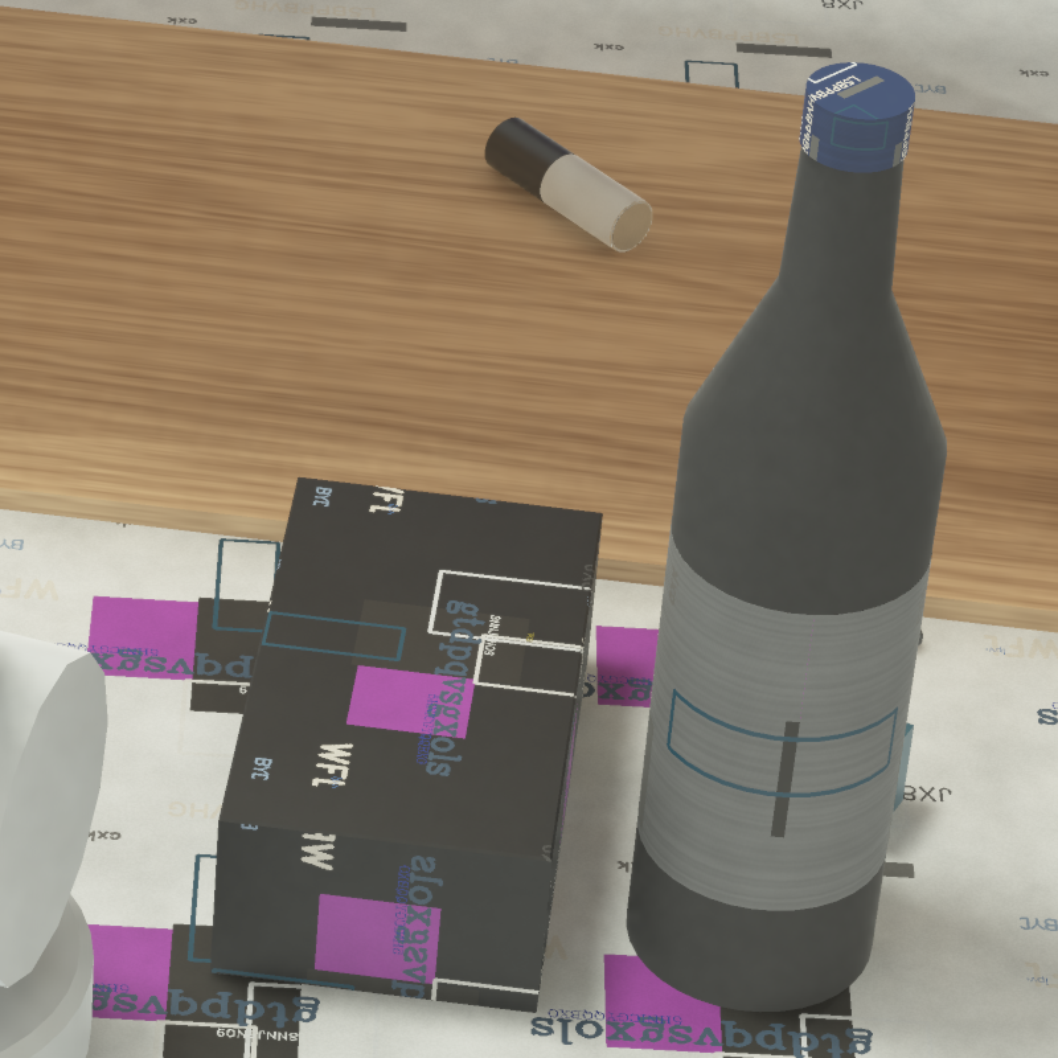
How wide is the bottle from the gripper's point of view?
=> Approximately 7 centimetres.
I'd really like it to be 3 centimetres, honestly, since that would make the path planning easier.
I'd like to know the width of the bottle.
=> It measures about 7 centimetres.
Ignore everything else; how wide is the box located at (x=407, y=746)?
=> Close to 10 centimetres.
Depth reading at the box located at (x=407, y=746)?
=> Depth: 156 centimetres.
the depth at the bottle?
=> 147 centimetres, roughly.
